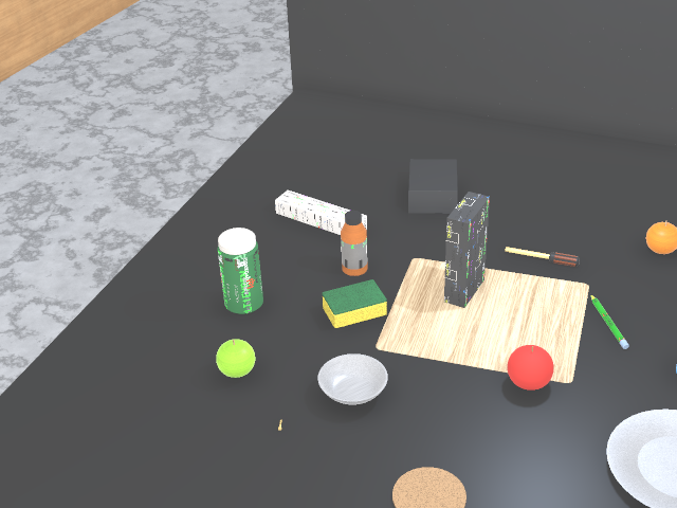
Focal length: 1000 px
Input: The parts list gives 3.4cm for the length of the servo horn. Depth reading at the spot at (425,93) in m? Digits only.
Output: 2.33
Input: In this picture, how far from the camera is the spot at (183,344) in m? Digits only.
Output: 1.69
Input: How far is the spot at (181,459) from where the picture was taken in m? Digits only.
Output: 1.48
